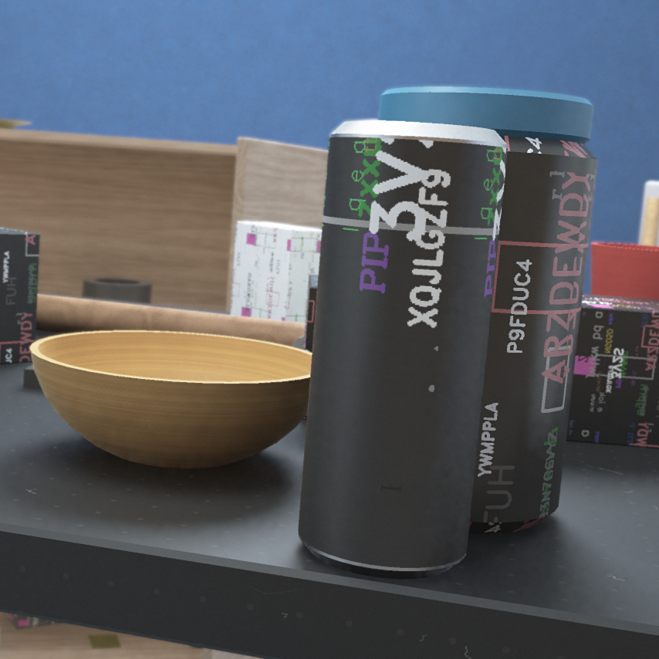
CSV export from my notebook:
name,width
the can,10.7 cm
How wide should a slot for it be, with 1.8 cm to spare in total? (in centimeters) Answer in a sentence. That would be 12.5 cm.
